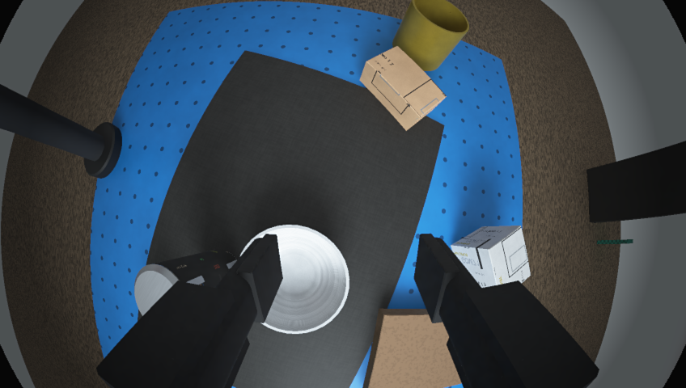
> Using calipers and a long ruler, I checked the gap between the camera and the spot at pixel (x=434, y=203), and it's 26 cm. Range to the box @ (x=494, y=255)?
18.8 cm
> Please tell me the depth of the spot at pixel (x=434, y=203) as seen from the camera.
26 cm
